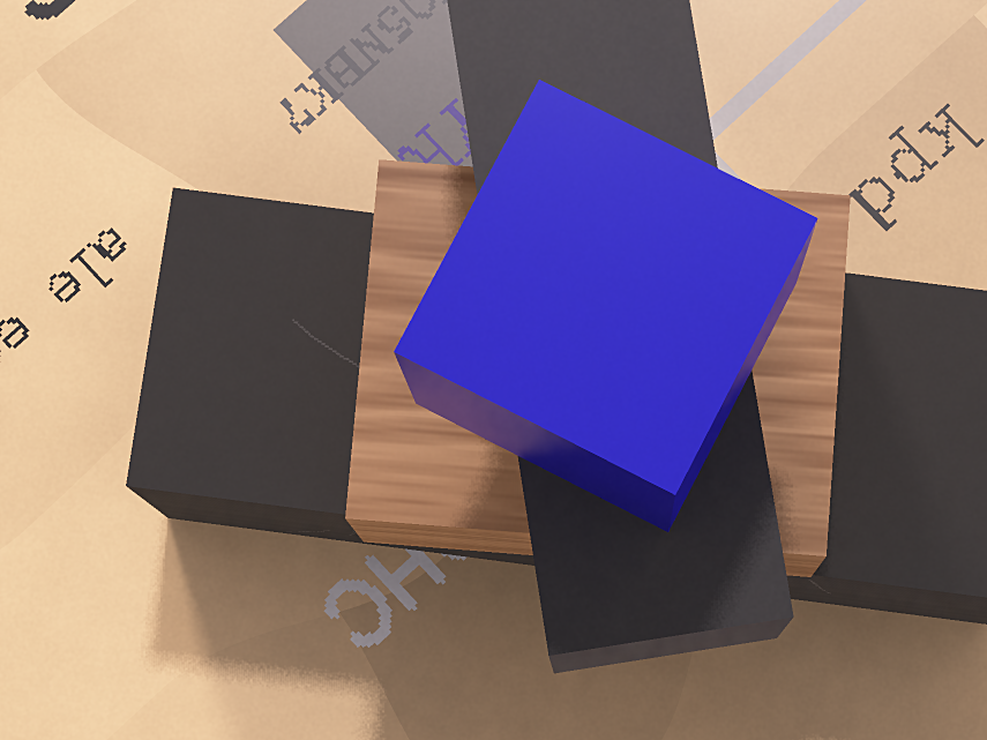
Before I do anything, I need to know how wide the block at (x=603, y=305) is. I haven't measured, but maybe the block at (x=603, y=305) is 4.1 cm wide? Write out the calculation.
Depth ≈ 29.1 cm
Endpoints: (458, 230), (747, 377)
Apparent span = √((747 - 458)² + (377 - 230)²) = 324 px
Focal length ≈ 2700 px
Actual span = depth × apparent span / focal length = 29.1 × 324 / 2700 = 3.5 cm
